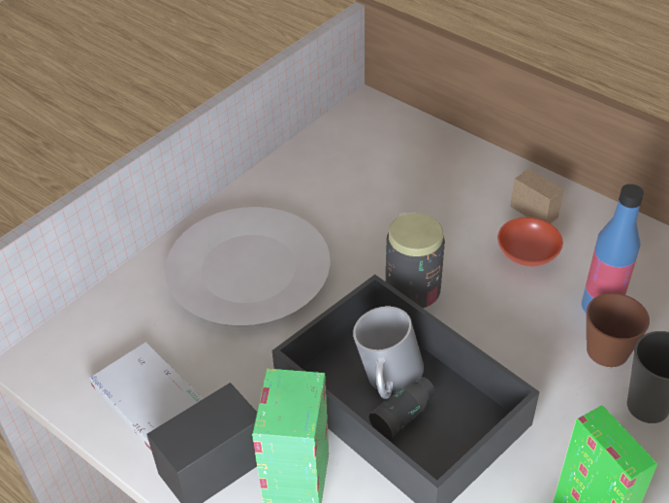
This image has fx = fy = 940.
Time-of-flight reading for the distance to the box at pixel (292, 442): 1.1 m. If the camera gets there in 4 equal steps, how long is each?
It works out to 0.275 m.
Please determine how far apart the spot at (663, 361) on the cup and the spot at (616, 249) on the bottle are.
It comes to 0.172 m.
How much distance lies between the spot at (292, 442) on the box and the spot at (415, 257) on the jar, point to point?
Straight line: 0.394 m.
